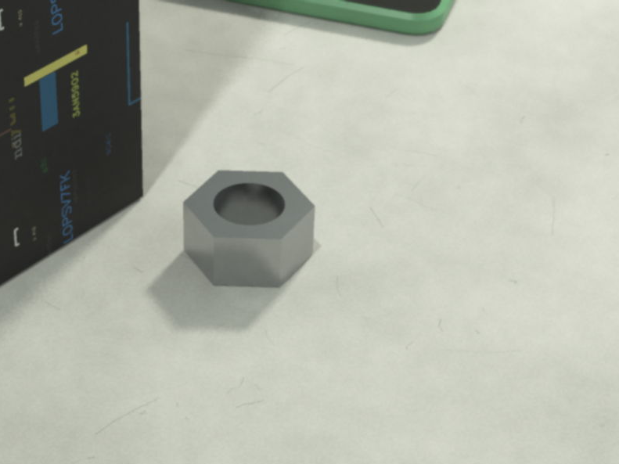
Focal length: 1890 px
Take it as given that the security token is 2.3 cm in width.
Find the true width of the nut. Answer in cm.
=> Around 3.7 centimetres, I'd say.
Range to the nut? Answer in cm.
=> Looks like 52.2 centimetres.
